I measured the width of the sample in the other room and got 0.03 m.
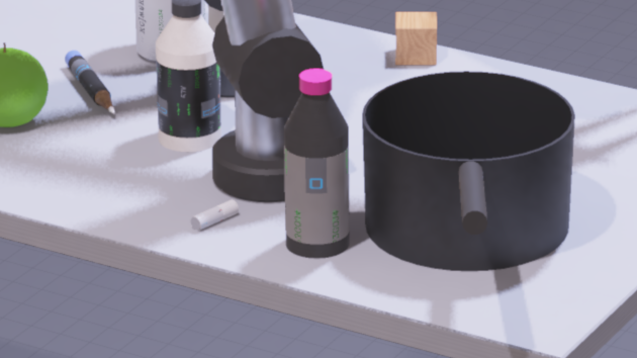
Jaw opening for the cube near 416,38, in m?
approx. 0.04 m
